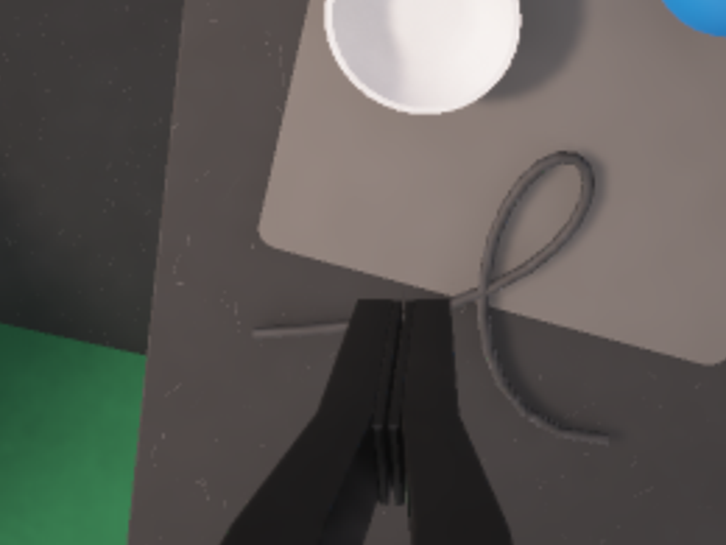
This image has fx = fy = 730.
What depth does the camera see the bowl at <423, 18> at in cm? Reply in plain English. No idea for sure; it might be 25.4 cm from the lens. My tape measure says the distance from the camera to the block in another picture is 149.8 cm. The camera depth at the bowl at <423, 18> is 31.9 cm.
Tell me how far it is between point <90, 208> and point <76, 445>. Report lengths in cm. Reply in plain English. The 3D distance between point <90, 208> and point <76, 445> comes to 44.3 cm.
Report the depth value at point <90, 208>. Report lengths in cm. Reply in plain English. Point <90, 208> is at a depth of 147.6 cm.
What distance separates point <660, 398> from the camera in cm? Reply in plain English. The depth of point <660, 398> is 44.3 cm.
